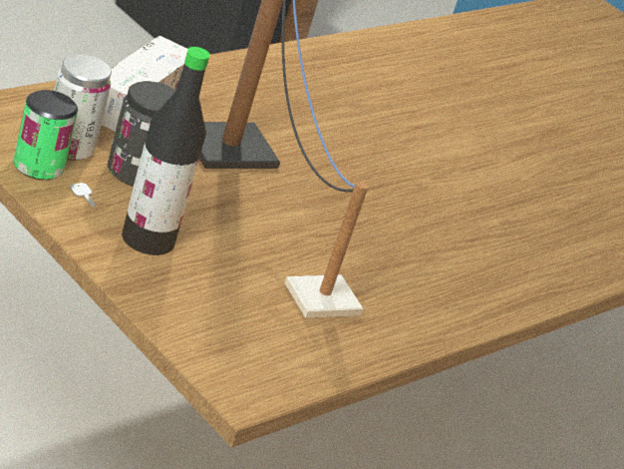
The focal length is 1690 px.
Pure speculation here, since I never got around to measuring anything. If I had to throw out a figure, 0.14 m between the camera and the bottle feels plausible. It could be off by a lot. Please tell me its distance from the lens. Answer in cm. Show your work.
Real size ~ 7.4 cm
Endpoints: (144, 143), (198, 158)
Size in the image = sqrt((198 - 144)**2 + (158 - 143)**2) = 56 px
Depth = focal length * real size / size in the image = 1690 * 7.4 / 56 = 223.3 cm
